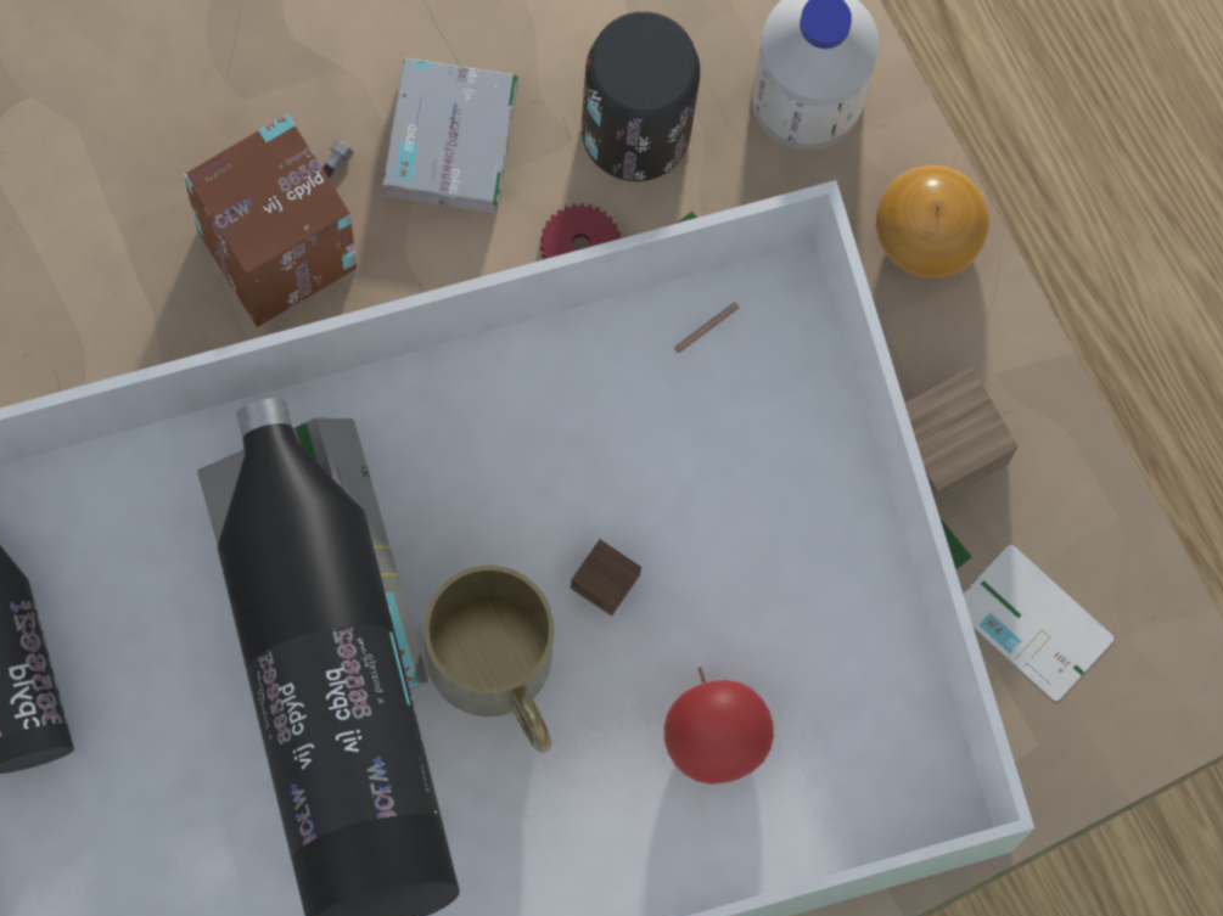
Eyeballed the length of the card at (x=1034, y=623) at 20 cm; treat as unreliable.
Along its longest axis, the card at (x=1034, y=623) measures 9 cm.
